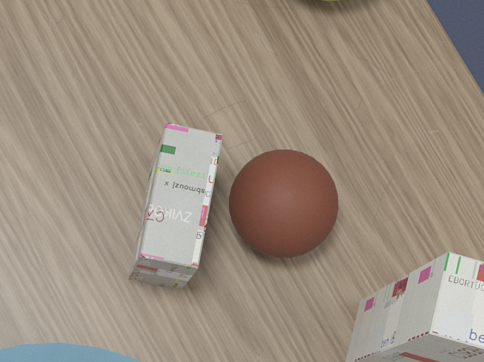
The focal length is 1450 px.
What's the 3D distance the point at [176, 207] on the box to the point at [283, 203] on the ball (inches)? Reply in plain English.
About 2.4 inches.
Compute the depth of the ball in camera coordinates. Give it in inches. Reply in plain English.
Looks like 28.6 inches.
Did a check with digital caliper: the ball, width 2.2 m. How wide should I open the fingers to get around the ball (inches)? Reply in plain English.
About 2.2 inches, going by the photo. Is 2.2 m a typo?
